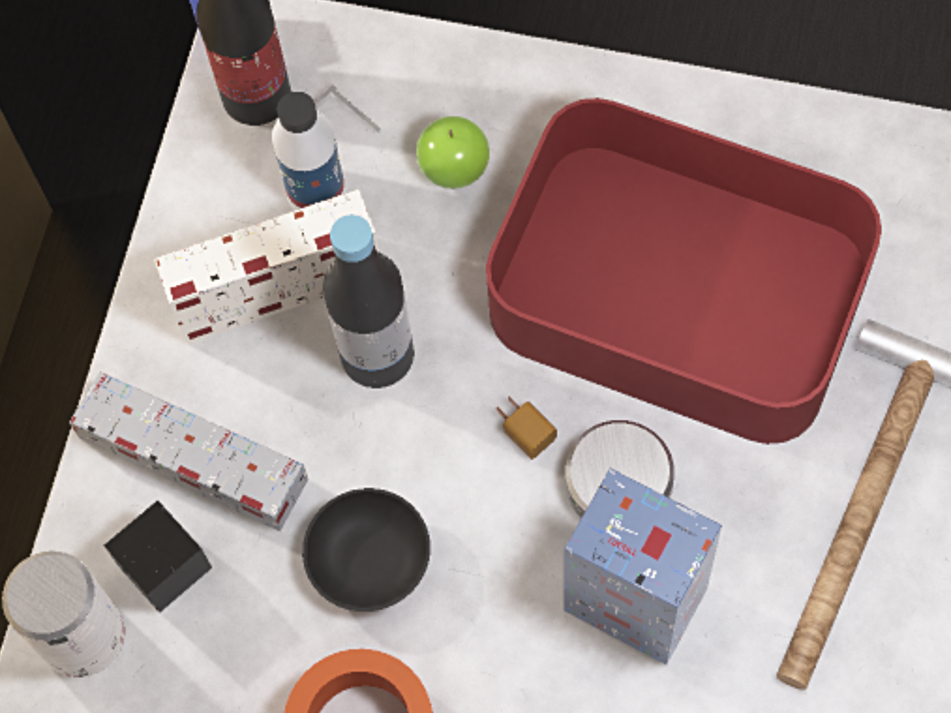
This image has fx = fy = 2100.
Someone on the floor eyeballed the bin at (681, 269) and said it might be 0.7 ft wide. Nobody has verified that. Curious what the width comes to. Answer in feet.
Approximately 1 ft
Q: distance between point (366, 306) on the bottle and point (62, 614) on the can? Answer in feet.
Approximately 1 ft
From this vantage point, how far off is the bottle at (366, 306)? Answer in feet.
Approximately 5.1 ft
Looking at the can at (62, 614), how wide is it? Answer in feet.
Approximately 0.2 ft
